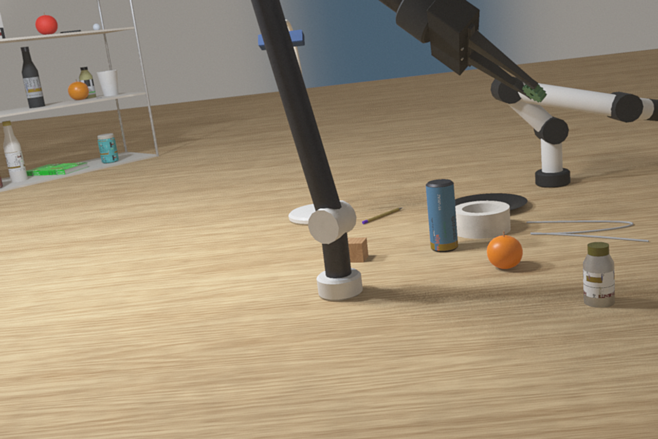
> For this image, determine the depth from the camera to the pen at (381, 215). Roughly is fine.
It's roughly 66 inches from the lens.
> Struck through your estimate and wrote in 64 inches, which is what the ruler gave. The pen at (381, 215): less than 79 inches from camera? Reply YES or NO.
YES.
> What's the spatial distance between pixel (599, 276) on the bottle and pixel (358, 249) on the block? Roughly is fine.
I get 18 inches.
